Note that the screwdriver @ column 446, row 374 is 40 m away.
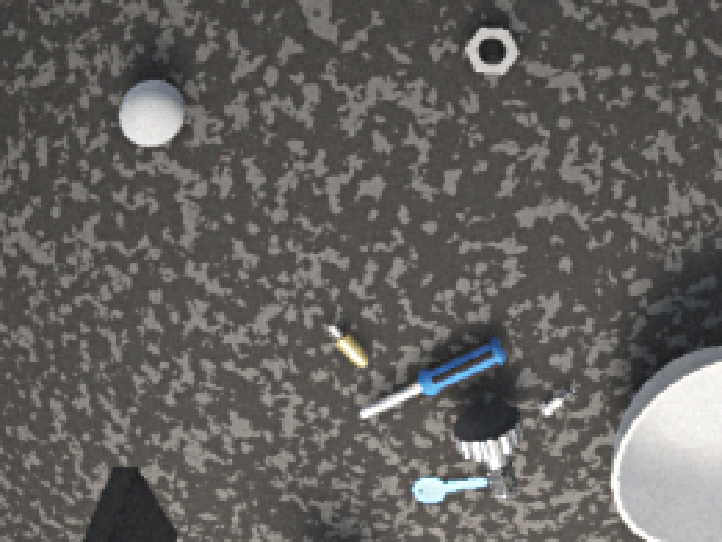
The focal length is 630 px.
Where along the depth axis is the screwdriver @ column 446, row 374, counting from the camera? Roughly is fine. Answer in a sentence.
40 m can't be right. It looks like about 40 cm.
